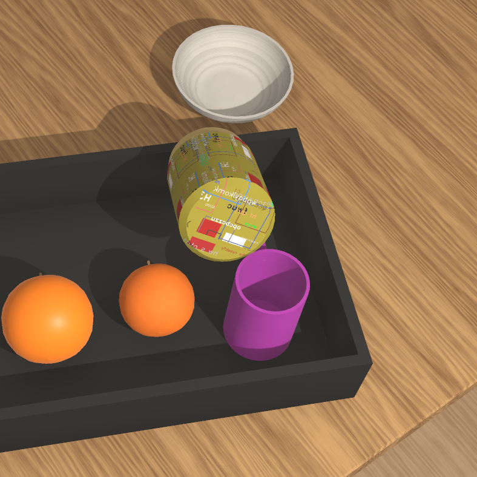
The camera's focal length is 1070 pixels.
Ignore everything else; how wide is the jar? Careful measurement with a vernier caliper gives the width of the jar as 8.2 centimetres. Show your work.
Physical span ≈ 8.2 cm (your figure)
There's nothing to calculate: the width is 8.2 cm.
